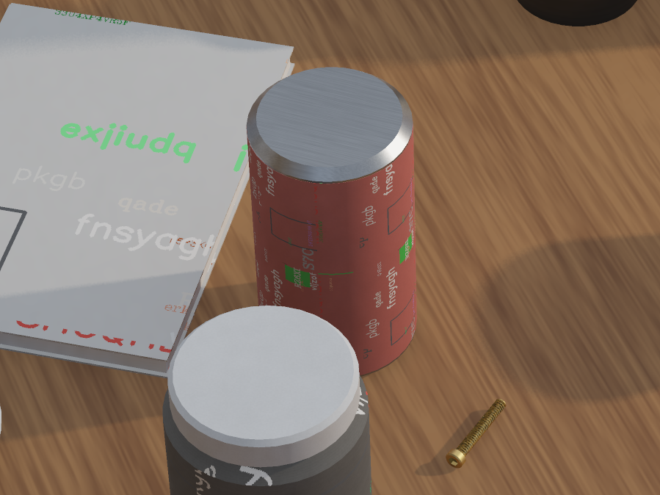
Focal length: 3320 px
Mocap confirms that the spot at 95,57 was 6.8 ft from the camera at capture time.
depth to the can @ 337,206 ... 5.9 ft
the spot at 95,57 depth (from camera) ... 6.8 ft
